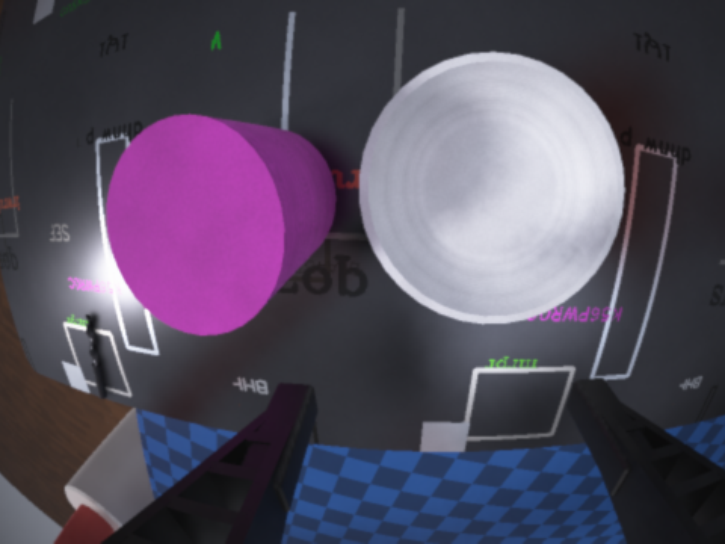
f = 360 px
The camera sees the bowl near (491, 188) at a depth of 12 centimeters.
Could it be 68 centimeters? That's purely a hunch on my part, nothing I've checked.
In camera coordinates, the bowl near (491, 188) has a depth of 12 centimeters.
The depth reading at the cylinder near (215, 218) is 8 centimeters.
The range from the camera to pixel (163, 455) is 20 centimeters.
